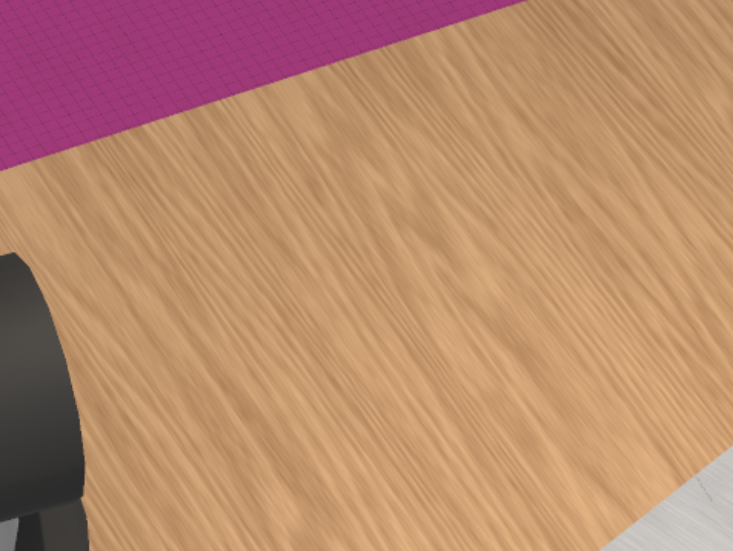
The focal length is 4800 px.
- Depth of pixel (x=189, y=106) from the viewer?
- About 3.23 m
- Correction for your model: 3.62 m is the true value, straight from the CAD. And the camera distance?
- 3.62 m
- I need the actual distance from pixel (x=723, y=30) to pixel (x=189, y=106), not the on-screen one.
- About 1.28 m
